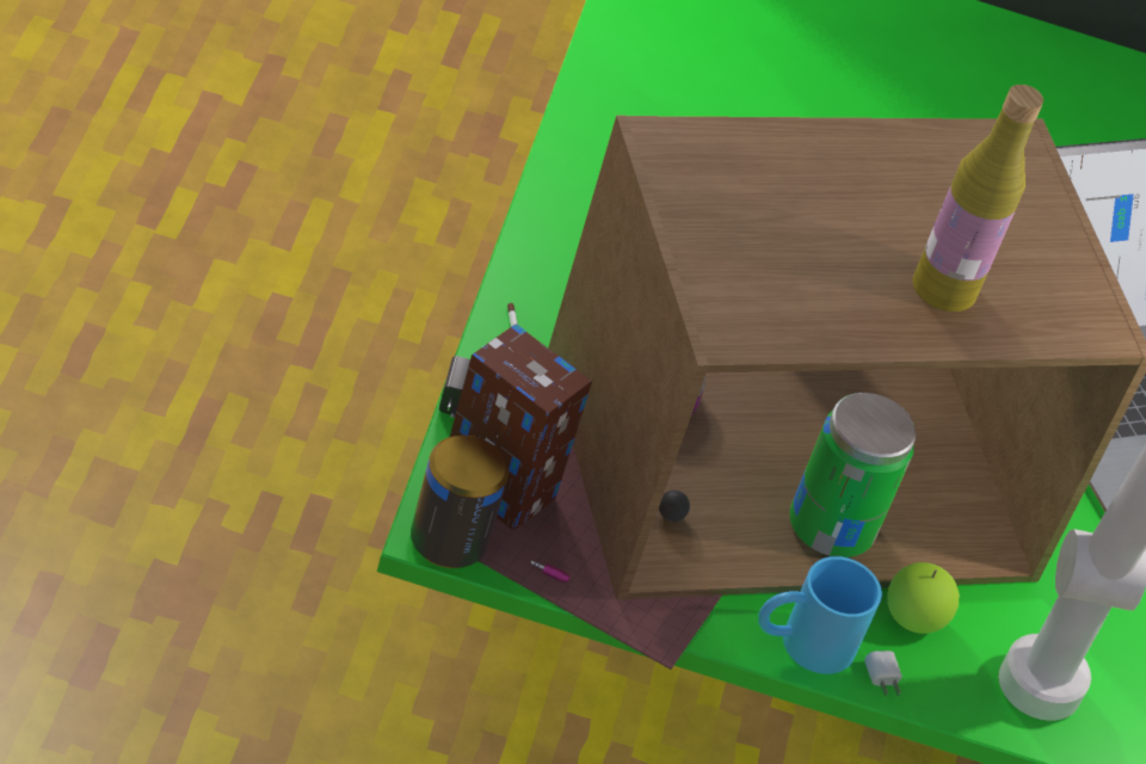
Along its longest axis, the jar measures 16 centimetres.
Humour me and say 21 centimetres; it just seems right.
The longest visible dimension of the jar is 16 centimetres.
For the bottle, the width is 6 centimetres.
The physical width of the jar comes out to 9 centimetres.
